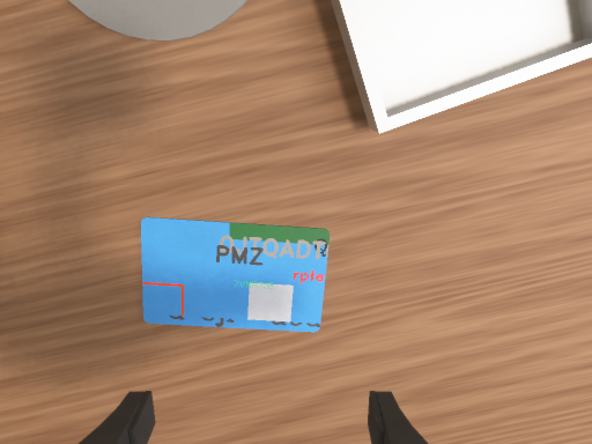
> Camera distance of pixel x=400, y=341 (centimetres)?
22.6
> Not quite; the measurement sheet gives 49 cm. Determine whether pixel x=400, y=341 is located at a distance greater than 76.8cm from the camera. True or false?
false
